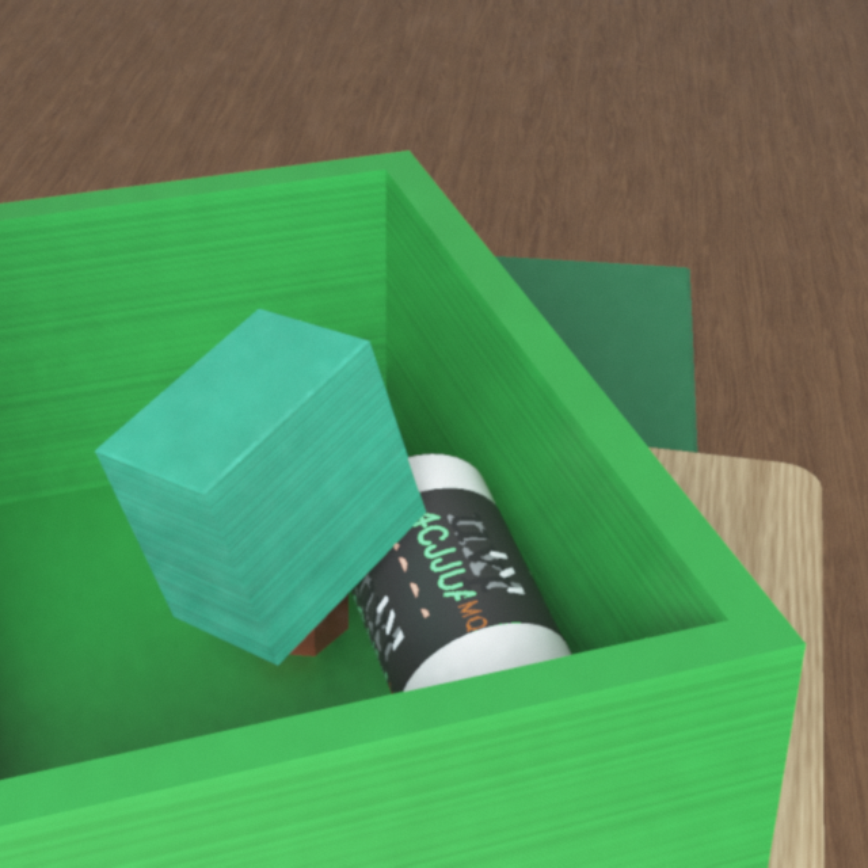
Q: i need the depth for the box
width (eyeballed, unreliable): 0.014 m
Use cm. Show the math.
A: Actual size ≈ 8.4 cm
Endpoints: (157, 582), (383, 387)
Size in the image = √((383 - 157)² + (582 - 387)²) = 298 px
Focal length ≈ 1740 px
Depth = focal length · actual size / size in the image = 1740 · 8.4 / 298 = 49.0 cm
